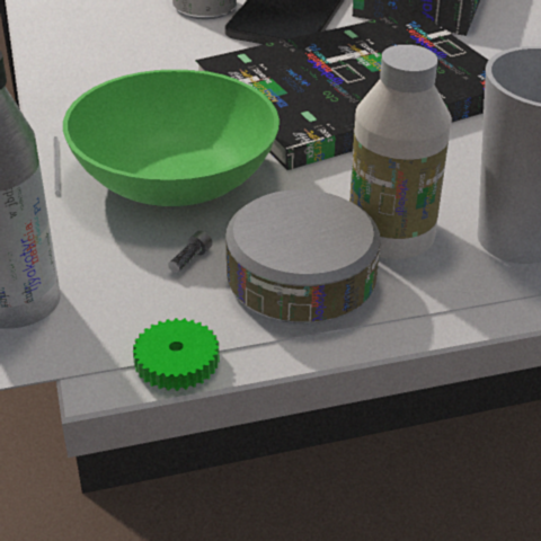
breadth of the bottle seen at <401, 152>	5.2 centimetres
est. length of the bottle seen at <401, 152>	12.4 centimetres
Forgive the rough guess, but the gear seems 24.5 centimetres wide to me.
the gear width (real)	4.3 centimetres
